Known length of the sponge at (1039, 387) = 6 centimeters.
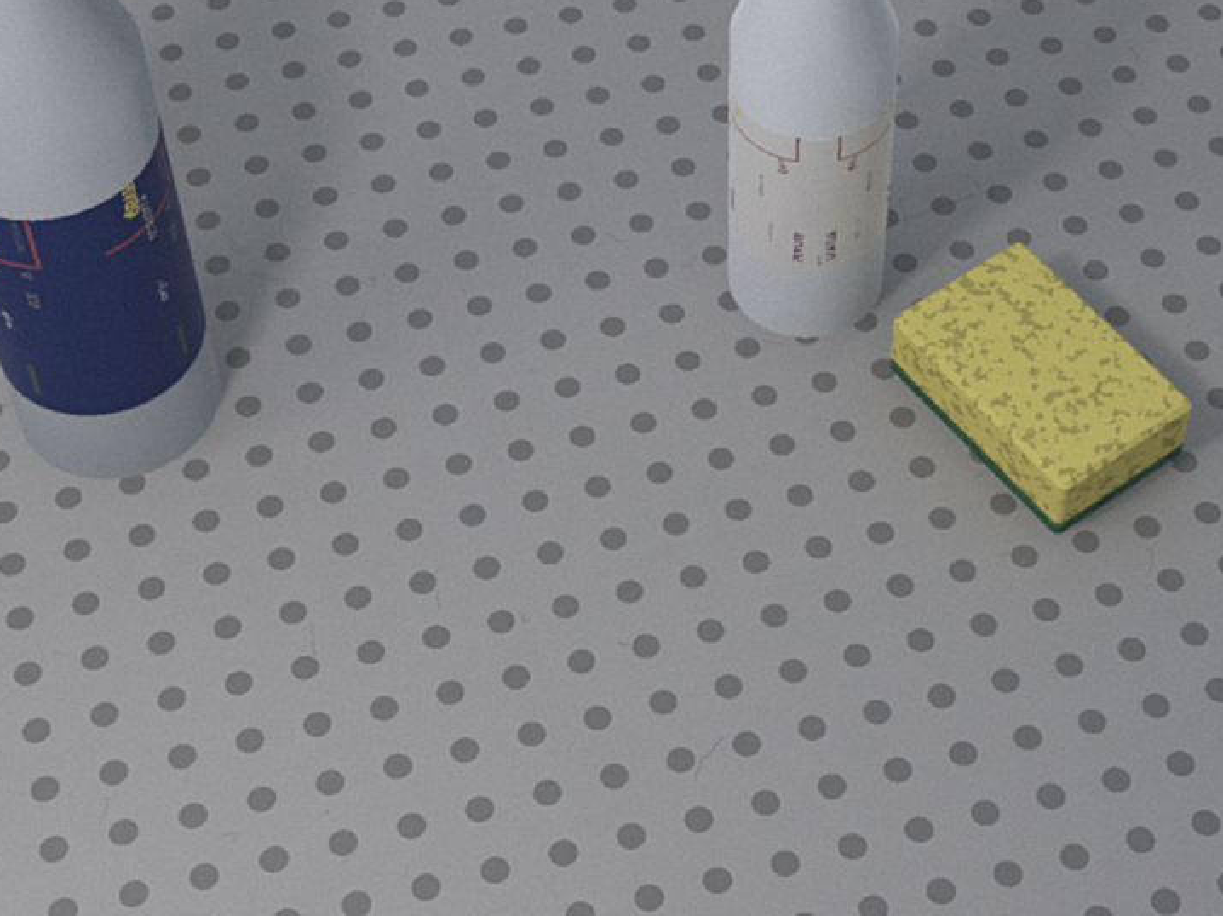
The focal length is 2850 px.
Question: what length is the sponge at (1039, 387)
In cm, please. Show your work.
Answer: True size = 6.0 cm (from the question)
No estimate is needed, so the answer is 6.0 cm.
